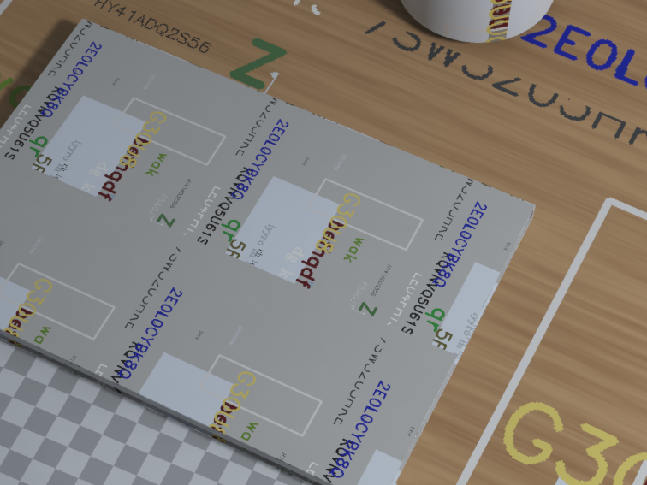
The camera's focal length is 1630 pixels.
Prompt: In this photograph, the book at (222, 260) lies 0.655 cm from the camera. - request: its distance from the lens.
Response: About 0.655 metres, going by the photo. Is 0.655 cm a typo?

